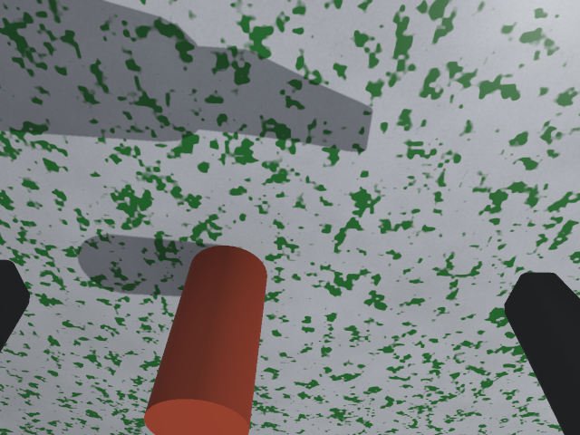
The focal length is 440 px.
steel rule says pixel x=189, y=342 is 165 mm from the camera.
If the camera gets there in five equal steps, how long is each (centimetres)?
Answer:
3.3cm
